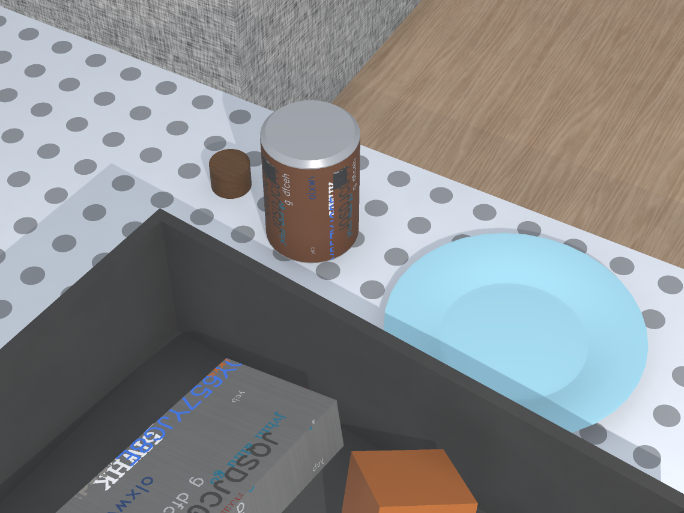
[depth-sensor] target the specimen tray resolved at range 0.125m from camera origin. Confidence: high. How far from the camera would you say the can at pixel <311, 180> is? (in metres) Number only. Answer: 0.903
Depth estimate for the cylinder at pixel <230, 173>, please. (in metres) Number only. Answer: 1.007
